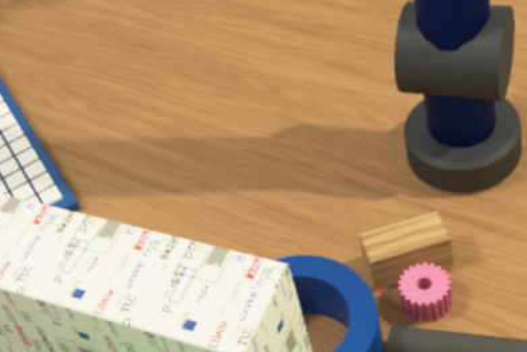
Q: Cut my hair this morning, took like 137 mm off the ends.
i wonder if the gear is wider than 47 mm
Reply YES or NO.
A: NO
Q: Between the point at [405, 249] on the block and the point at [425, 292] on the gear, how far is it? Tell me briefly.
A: Looks like 34 mm.
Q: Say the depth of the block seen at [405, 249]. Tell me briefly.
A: Approximately 828 mm.
